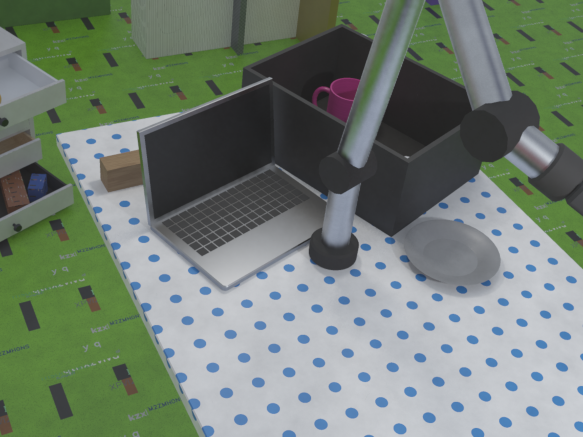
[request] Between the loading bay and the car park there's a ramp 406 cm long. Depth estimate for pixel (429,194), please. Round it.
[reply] 162 cm
